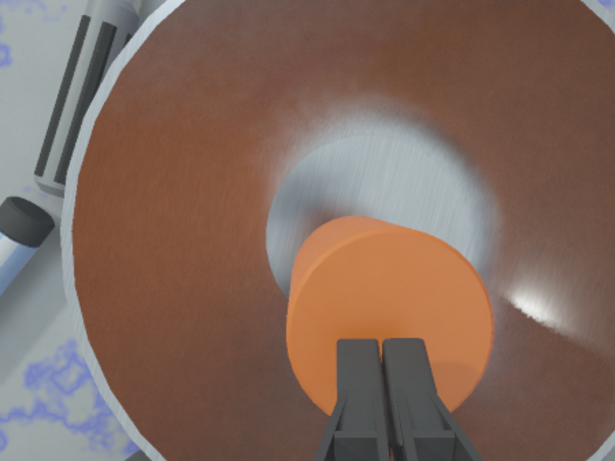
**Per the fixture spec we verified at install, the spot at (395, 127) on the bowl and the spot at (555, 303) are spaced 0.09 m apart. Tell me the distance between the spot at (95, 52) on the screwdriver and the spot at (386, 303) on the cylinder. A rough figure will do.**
0.14 m

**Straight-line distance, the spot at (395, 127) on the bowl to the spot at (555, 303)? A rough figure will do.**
0.09 m

